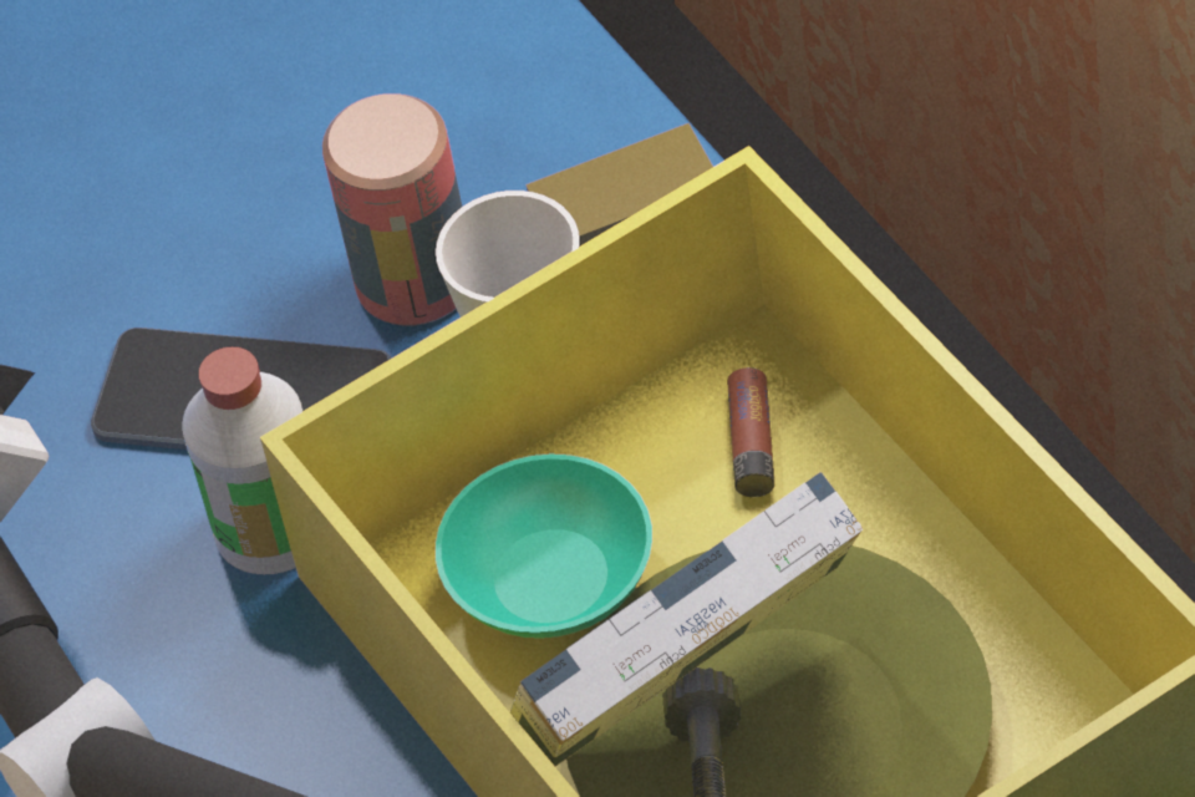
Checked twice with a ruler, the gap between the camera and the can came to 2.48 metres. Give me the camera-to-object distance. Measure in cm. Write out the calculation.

Distance = 248.0 cm, as given
There's nothing to calculate: the depth is 248.0 cm.
